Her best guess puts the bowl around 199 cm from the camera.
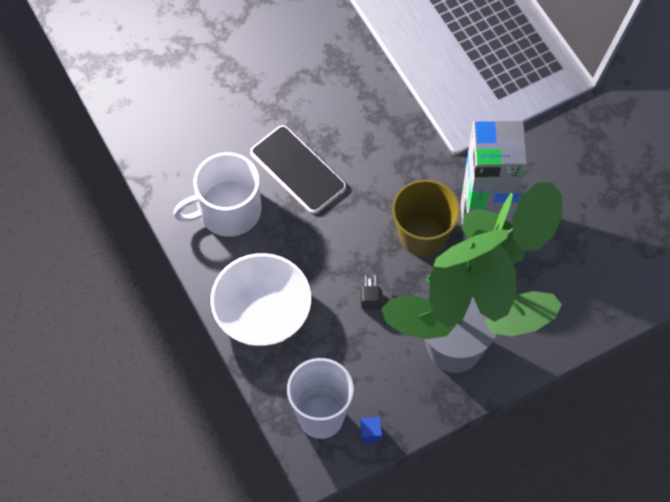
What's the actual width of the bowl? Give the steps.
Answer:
Distance from the camera ≈ 212.4 cm
Edges: (211, 299), (310, 299)
Apparent span = 310 − 211 = 99 px
Focal length ≈ 1560 px
Real span = distance from the camera × apparent span / focal length = 212.4 × 99 / 1560 = 13.5 cm
